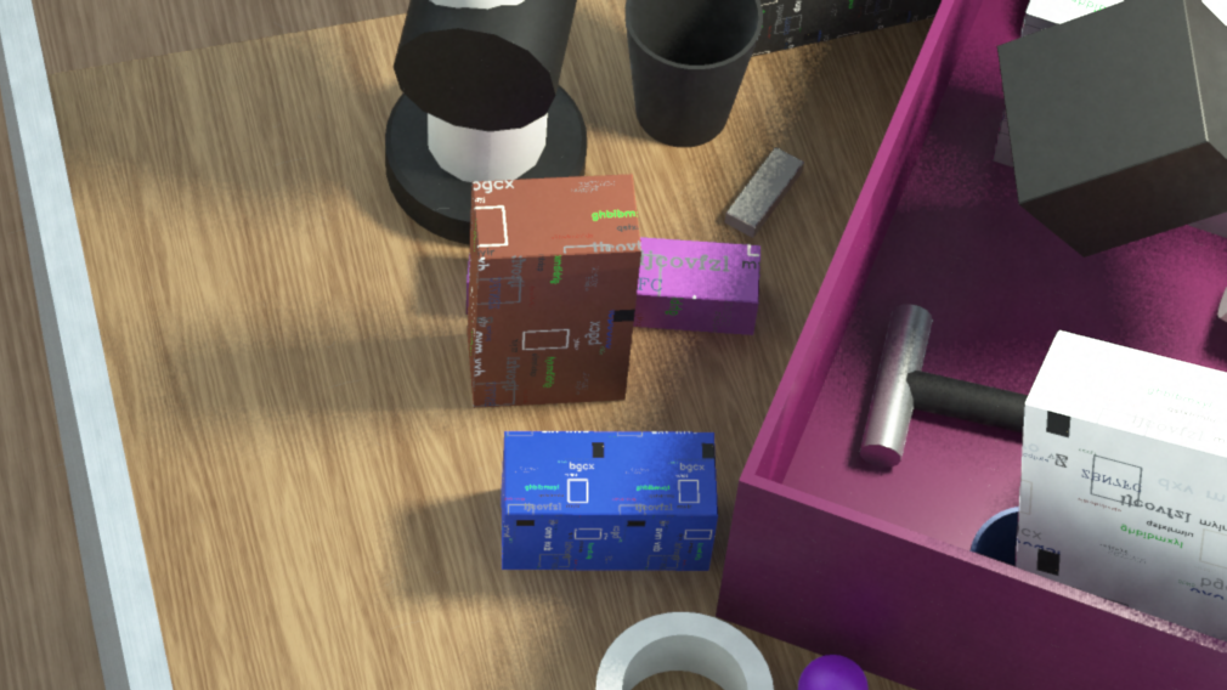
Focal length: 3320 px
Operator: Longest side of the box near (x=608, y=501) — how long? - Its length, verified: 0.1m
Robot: 0.1m.
